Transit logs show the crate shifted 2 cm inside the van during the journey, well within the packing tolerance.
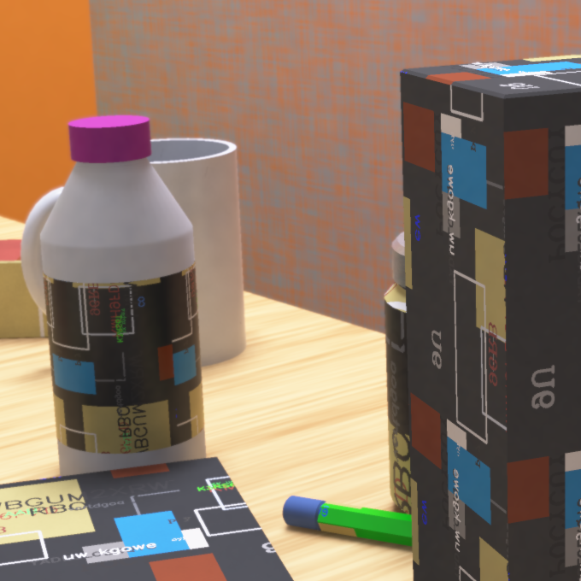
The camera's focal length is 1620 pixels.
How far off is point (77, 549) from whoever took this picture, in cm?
I'd estimate 52.8 cm.

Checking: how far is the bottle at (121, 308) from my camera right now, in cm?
Somewhere near 58.8 cm.

